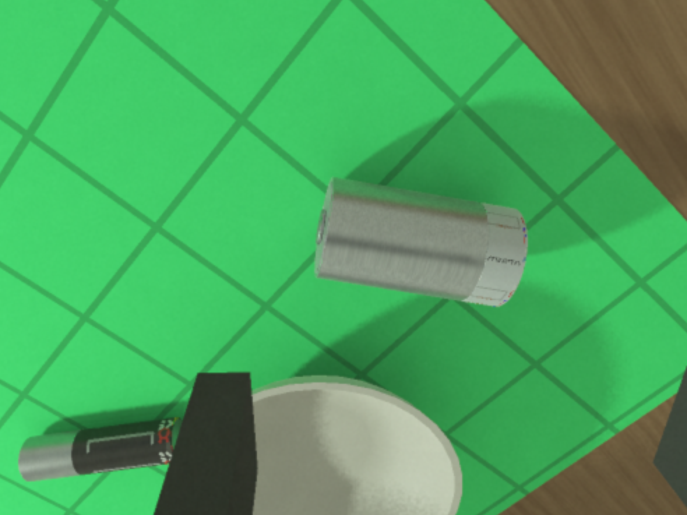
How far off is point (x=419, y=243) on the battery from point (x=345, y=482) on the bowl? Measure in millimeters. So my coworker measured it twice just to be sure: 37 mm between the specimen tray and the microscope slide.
134
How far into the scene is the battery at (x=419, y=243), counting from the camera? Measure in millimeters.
157
